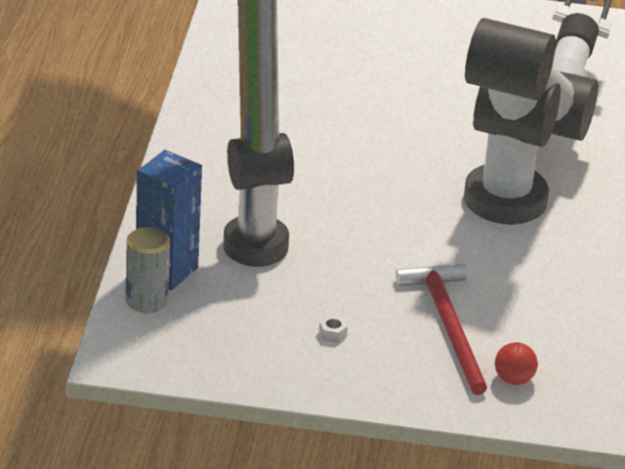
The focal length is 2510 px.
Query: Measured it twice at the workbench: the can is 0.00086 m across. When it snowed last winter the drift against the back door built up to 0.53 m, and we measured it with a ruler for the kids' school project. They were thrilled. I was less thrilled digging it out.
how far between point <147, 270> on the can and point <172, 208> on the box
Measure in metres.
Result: 0.1 m
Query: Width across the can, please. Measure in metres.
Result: Roughly 0.06 m. The 0.00086 m figure must have the wrong number or unit.
